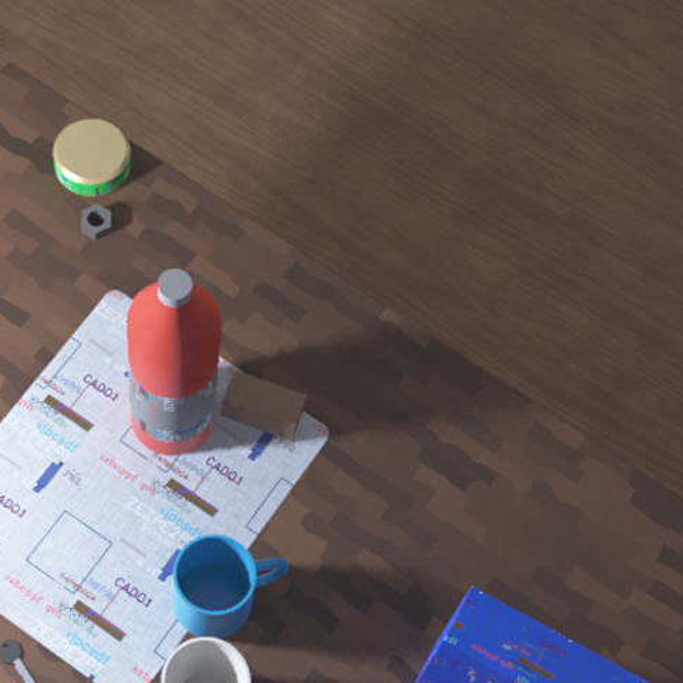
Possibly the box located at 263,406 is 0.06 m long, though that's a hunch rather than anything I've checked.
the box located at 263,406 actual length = 0.08 m
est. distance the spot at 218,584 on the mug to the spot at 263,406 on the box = 0.19 m
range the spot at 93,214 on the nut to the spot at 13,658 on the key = 0.5 m
